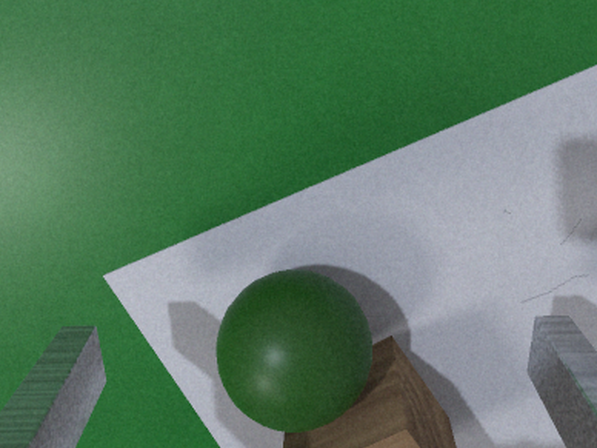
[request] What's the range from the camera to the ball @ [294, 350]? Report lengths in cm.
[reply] 14.2 centimeters from the camera.
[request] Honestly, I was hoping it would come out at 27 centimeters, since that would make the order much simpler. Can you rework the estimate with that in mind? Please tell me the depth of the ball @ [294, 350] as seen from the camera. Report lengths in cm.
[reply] I'd say 14.2 centimeters.
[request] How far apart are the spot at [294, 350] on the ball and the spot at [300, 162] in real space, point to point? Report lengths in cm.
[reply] Looks like 5.2 centimeters.
